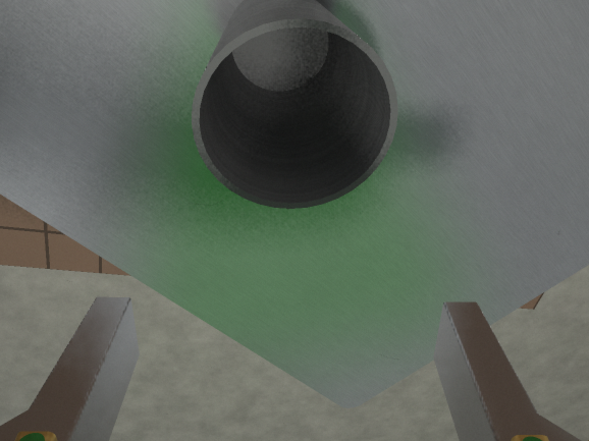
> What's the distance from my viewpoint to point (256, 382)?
142.6 cm from the camera.
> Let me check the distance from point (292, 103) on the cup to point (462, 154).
Estimated: 11.9 cm.
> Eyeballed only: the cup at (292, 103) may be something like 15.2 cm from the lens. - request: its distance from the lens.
I'd estimate 30.3 cm.
